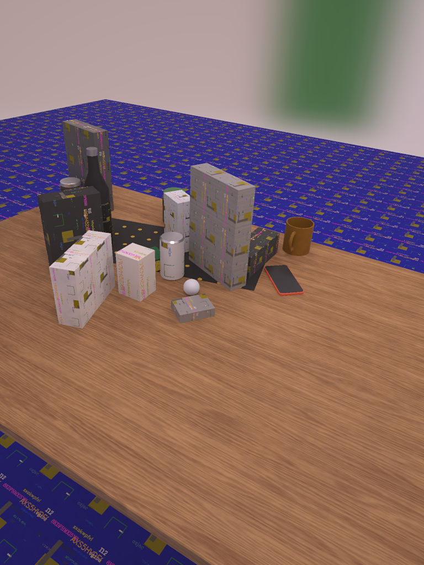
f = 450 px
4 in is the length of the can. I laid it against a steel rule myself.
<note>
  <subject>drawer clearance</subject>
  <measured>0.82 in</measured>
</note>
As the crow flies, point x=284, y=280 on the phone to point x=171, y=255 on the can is 10 in.
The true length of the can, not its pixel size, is 4 in.
